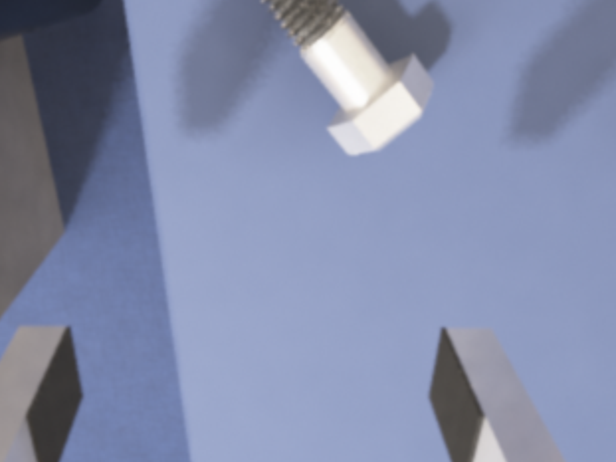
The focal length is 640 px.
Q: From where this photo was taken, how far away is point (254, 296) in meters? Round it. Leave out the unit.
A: 0.21
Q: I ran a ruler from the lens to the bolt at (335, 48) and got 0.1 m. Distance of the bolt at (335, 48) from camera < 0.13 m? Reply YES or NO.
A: YES
